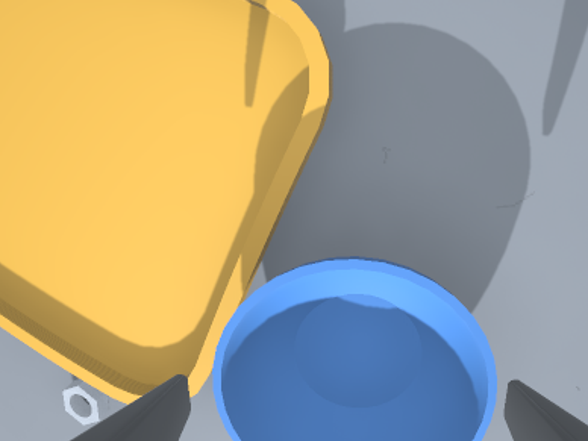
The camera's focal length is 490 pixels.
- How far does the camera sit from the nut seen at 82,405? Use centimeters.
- It's 21.3 centimeters away.
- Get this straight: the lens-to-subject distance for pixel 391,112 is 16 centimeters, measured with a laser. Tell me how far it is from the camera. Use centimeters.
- That's 16 centimeters.
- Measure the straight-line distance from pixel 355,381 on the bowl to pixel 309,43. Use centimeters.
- I get 12 centimeters.
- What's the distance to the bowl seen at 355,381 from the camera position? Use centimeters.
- The depth is 17.6 centimeters.
